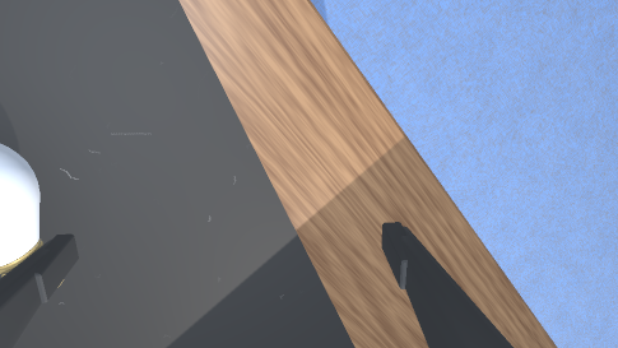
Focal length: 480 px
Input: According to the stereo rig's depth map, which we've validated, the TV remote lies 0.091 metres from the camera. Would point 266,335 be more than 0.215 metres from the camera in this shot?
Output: yes
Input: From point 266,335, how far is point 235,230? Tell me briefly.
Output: 0.09 metres or so.
